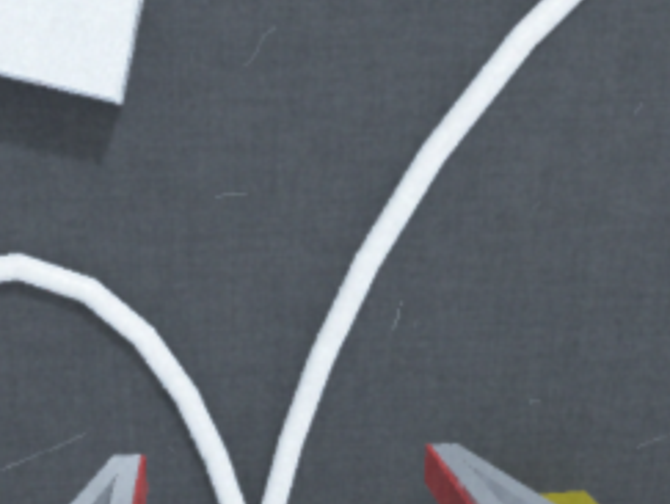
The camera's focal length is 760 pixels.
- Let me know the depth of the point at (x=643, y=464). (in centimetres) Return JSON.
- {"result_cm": 20.4}
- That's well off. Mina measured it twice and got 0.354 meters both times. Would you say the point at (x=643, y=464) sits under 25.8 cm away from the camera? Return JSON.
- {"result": false}
